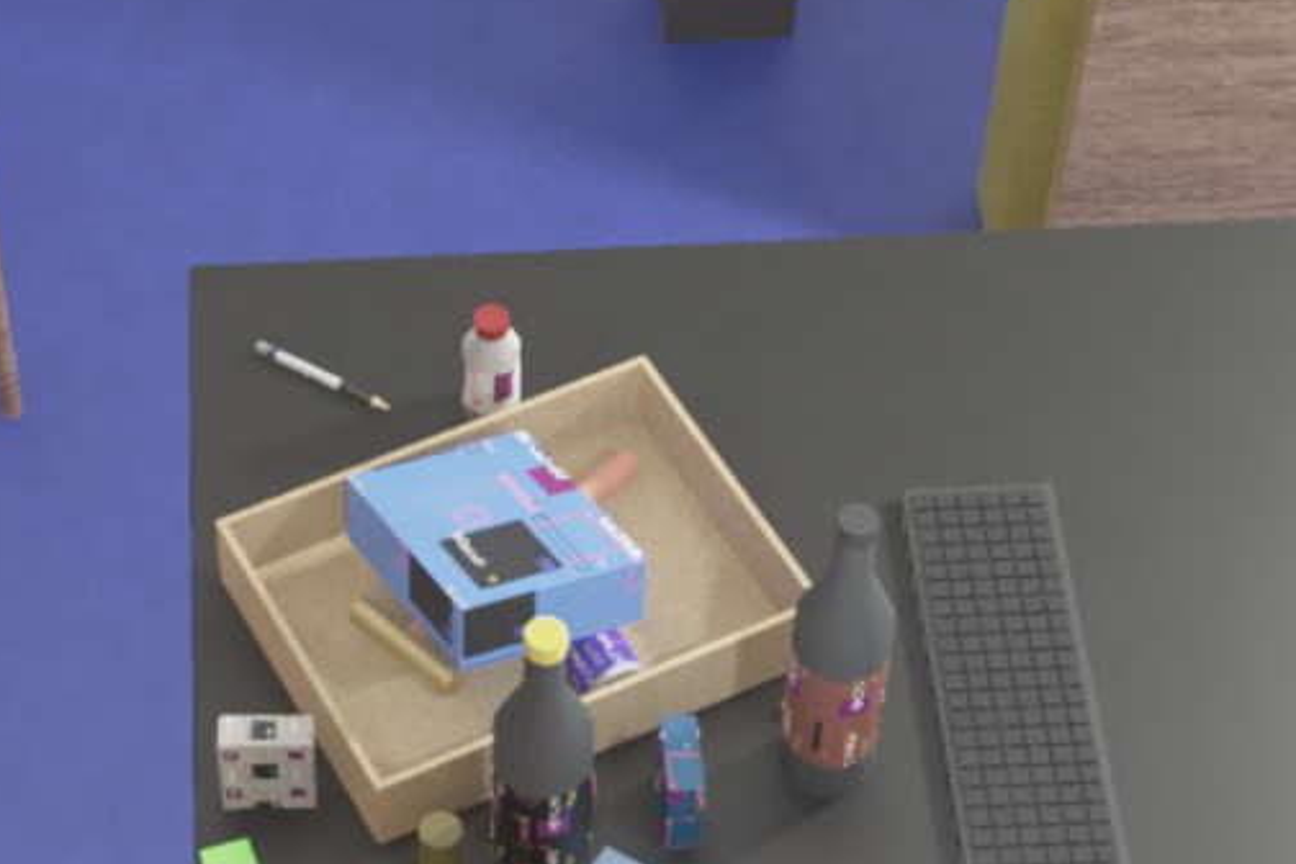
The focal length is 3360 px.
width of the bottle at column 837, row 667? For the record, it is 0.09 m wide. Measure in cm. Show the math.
True size ≈ 9.0 cm, as given
There's nothing to calculate: the width is 9.0 cm.
